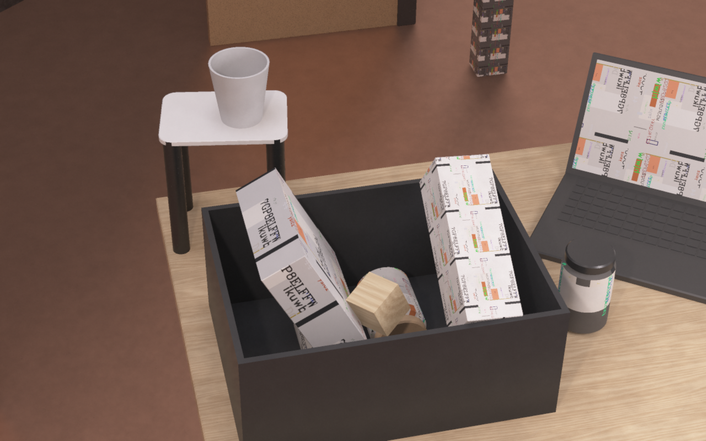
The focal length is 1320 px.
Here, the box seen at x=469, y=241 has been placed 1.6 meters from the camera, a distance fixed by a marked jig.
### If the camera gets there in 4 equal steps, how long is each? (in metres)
That comes to 0.4 meters.

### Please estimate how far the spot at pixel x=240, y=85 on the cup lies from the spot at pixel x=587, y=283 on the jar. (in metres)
I get 0.5 meters.

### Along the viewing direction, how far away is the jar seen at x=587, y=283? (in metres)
Depth: 1.7 meters.

